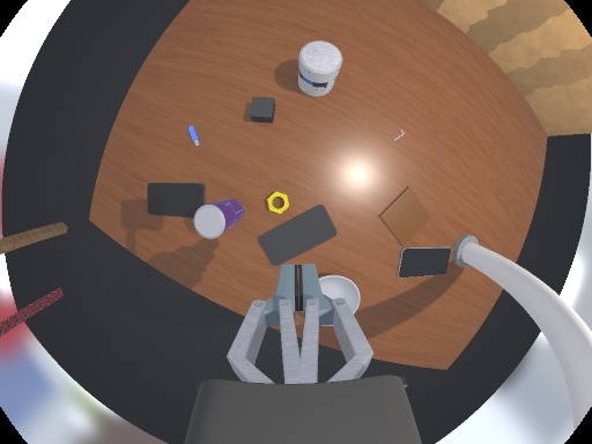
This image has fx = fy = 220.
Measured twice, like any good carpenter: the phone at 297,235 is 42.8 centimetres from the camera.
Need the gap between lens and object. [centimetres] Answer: Measured from the camera, the phone at 297,235 is 42.8 centimetres away.
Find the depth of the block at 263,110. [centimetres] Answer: Seen from the camera, the block at 263,110 lies at a depth of 35.4 centimetres.
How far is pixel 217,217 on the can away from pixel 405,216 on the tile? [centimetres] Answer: The vector from pixel 217,217 on the can to pixel 405,216 on the tile has a length of 36.9 centimetres.
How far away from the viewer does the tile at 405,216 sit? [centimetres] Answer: Measured from the camera, the tile at 405,216 is 42.5 centimetres away.
